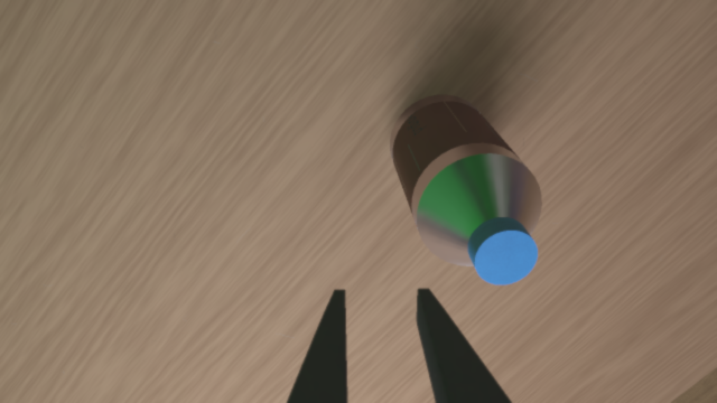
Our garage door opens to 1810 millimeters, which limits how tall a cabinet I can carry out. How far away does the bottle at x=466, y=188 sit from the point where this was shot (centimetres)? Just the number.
29.1

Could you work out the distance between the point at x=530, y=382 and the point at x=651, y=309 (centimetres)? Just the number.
11.9

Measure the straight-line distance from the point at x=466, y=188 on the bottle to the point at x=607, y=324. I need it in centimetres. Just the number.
28

